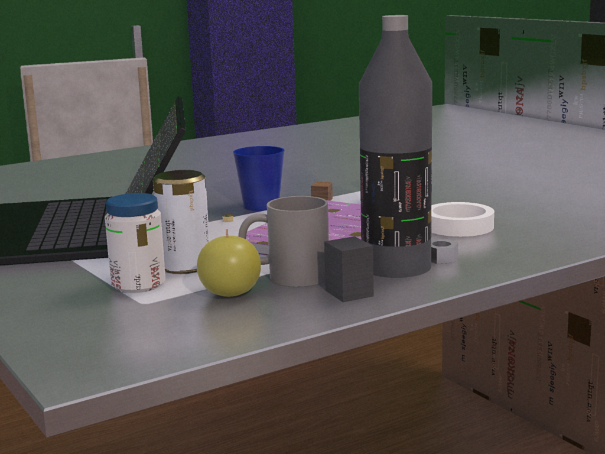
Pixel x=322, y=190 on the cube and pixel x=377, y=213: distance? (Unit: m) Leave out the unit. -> 0.374
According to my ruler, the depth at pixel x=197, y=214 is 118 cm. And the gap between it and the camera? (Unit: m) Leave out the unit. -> 1.18
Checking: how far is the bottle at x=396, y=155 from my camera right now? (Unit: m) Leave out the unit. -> 1.116
